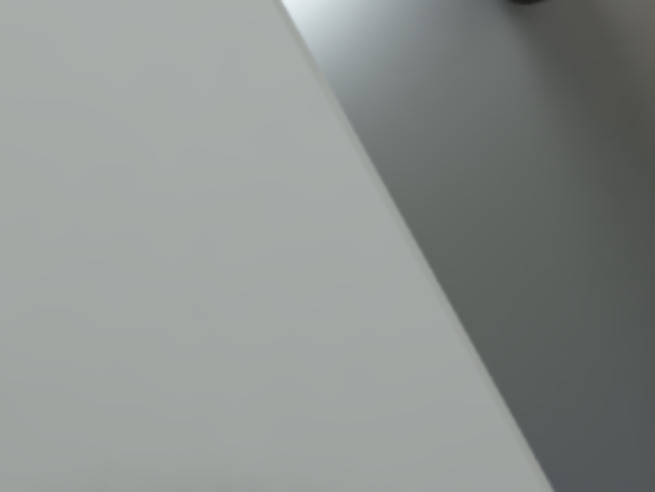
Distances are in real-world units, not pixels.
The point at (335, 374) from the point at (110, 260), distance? roughly 2.2 inches
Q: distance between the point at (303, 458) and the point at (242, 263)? roughly 1.8 inches
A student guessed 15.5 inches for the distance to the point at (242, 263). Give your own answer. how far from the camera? roughly 8.5 inches
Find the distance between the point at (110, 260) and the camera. roughly 8.3 inches
